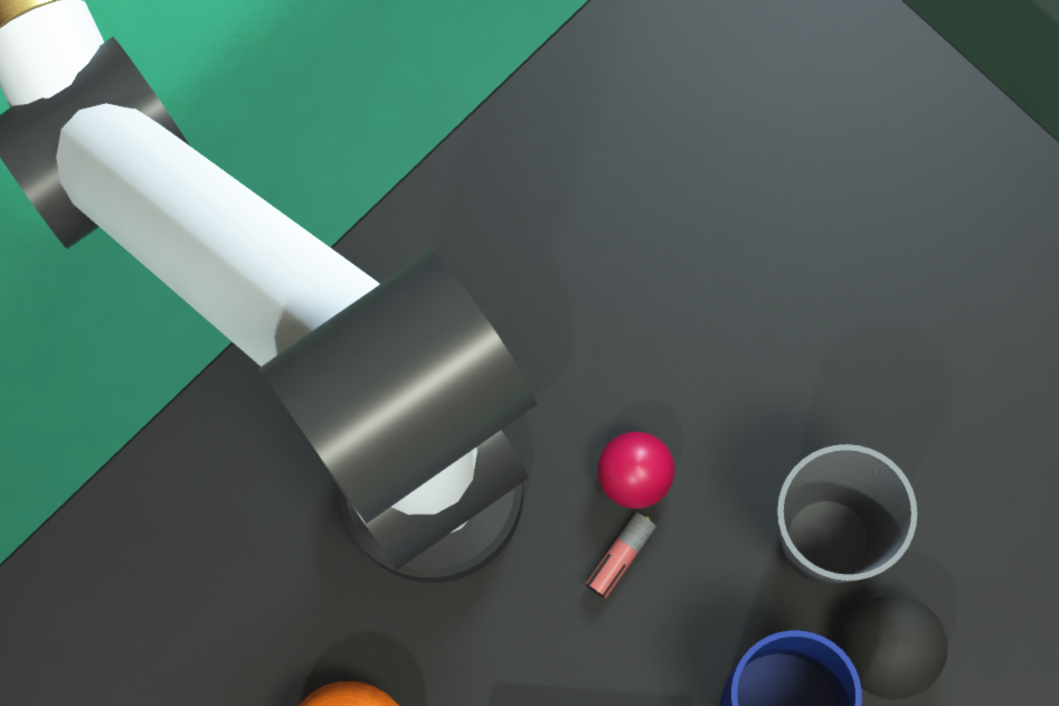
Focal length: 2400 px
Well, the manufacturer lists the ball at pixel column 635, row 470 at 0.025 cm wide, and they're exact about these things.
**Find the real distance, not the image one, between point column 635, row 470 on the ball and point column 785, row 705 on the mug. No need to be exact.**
Roughly 15 cm.

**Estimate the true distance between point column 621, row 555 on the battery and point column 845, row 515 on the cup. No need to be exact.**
Roughly 13 cm in a straight line.

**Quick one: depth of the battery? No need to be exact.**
That's 134 cm.

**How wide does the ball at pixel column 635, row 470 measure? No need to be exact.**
0.025 cm can't be right. It looks like about 4 cm.

